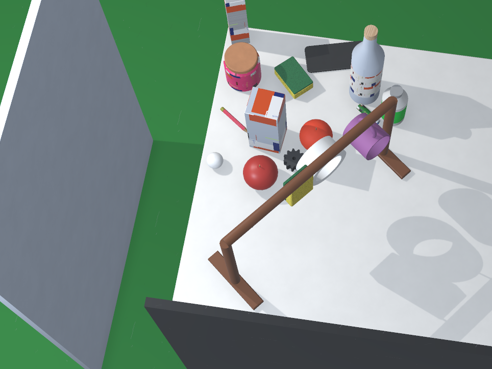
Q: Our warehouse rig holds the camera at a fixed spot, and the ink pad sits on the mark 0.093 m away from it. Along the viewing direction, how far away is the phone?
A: 2.43 m
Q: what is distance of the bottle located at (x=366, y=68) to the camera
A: 2.21 m
